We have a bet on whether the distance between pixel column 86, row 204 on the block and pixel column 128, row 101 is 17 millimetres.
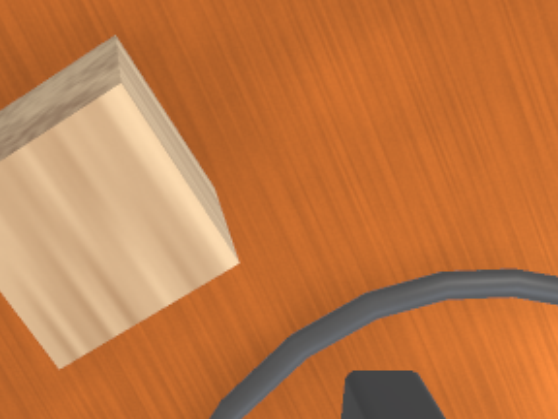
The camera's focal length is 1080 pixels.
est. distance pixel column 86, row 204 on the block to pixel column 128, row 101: 21 millimetres.
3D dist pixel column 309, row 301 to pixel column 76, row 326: 74 millimetres.
